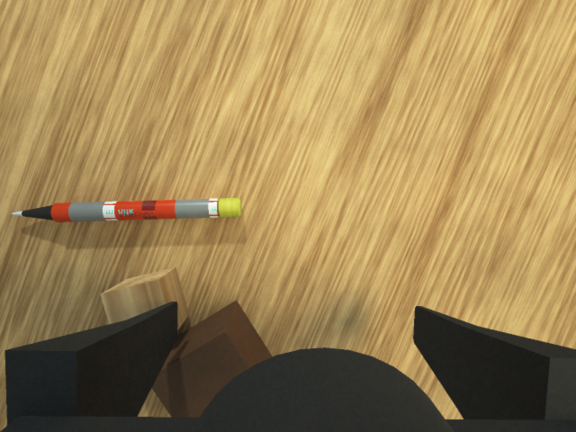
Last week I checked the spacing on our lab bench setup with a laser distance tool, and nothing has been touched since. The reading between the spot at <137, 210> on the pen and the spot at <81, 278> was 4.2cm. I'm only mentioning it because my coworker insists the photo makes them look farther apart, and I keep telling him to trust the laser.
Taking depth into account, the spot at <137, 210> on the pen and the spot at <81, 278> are 4.2cm apart.
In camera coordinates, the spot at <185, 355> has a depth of 11.7cm.
